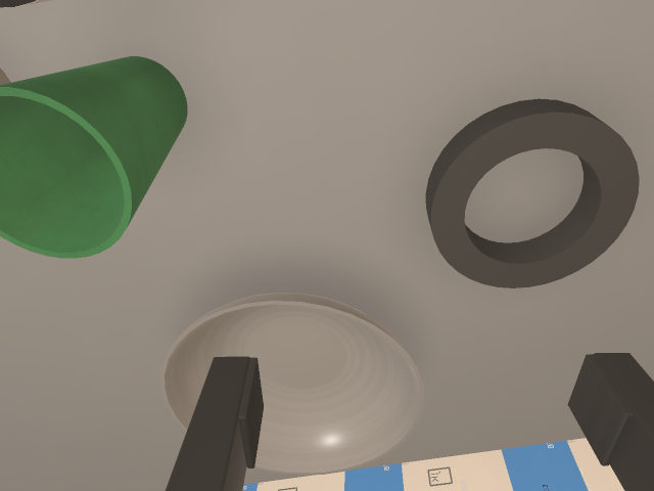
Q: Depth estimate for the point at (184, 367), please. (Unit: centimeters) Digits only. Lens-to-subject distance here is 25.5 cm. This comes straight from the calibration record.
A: 25.5
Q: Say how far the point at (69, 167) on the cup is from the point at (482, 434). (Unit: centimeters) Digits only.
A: 29.1
